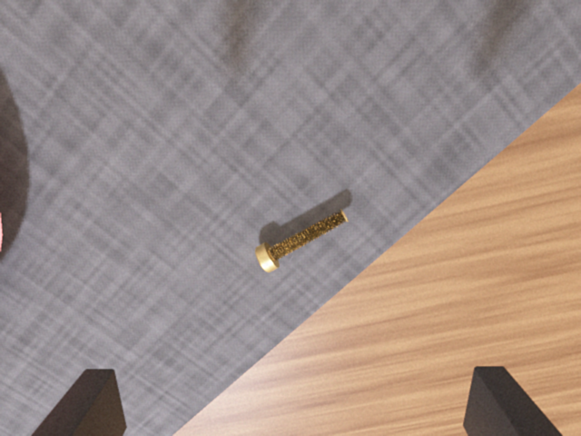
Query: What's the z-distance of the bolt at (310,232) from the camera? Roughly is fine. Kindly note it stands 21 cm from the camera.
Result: 21 cm
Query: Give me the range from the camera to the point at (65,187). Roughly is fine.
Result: ~21 cm
